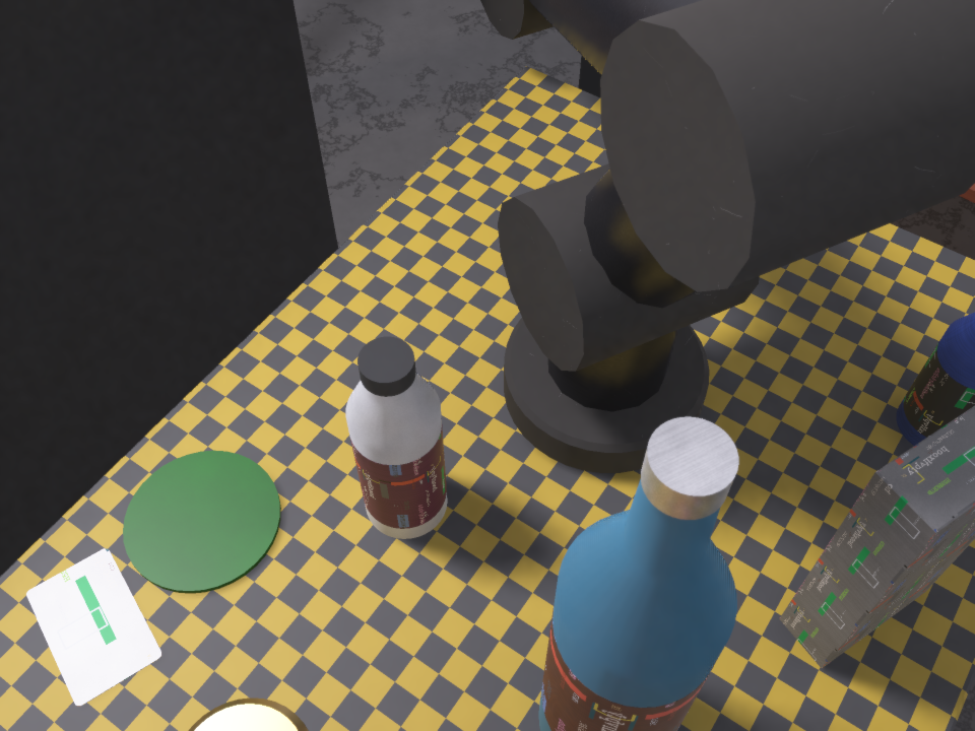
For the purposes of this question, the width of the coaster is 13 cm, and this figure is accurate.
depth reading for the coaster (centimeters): 83.3
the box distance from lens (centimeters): 61.3
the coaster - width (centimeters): 13
